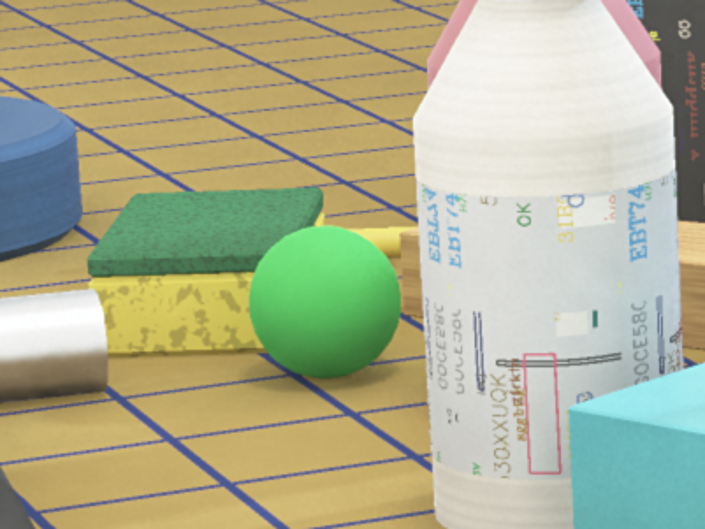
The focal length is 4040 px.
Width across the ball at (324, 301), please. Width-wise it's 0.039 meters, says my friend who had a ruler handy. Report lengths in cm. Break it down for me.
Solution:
Real span = 3.9 cm (your figure)
There's nothing to calculate: the width is 3.9 cm.
